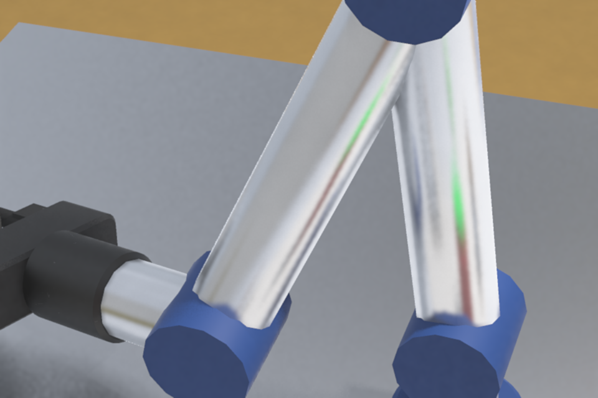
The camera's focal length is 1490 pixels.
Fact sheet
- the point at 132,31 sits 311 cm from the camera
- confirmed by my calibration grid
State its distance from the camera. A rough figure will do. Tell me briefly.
311 cm from the camera.
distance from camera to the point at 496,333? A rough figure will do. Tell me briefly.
Depth: 88 cm.
